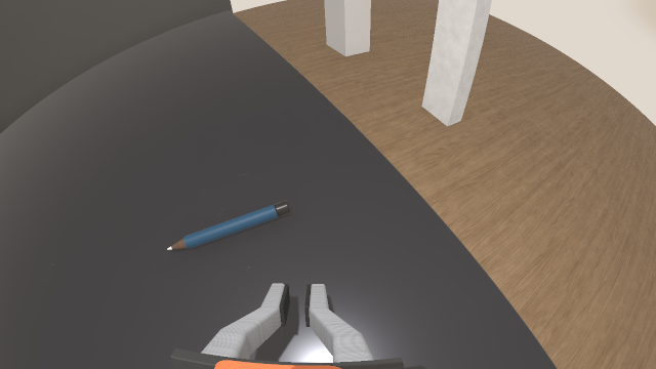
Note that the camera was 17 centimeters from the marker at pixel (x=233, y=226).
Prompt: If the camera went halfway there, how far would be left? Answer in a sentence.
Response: That would be 8.5 centimeters.

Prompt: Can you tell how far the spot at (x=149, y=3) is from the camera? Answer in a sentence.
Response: The camera is 47.5 centimeters from the spot at (x=149, y=3).

